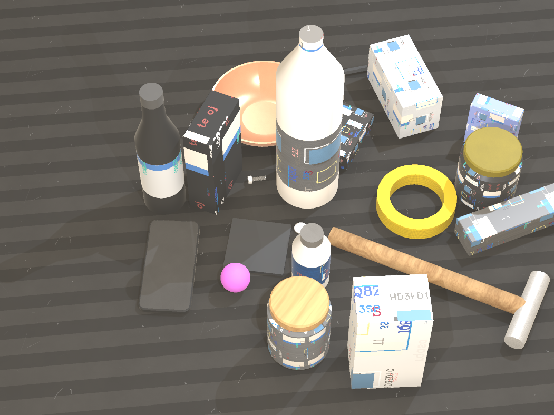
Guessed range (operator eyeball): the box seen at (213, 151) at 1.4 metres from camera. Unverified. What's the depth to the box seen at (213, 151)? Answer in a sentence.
The z-distance from the camera to the box seen at (213, 151) is 1.65 metres.

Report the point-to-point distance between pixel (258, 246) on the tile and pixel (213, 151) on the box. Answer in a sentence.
Measured in 3D, the distance from pixel (258, 246) on the tile to pixel (213, 151) on the box is 0.16 metres.

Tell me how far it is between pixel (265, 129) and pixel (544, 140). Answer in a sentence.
Taking depth into account, pixel (265, 129) and pixel (544, 140) are 0.41 metres apart.

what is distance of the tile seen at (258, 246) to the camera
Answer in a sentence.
The tile seen at (258, 246) is at a depth of 1.73 metres.

